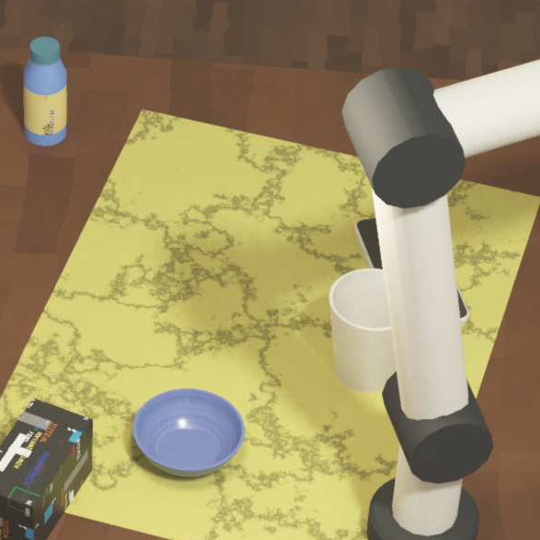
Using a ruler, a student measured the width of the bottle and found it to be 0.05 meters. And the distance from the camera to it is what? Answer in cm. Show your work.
Physical span ≈ 5.0 cm (your figure)
Edges: (24, 91), (66, 91)
Apparent span = 66 - 24 = 42 px
Focal length ≈ 2810 px
Depth = focal length × physical span / apparent span = 2810 × 5.0 / 42 = 334.5 cm
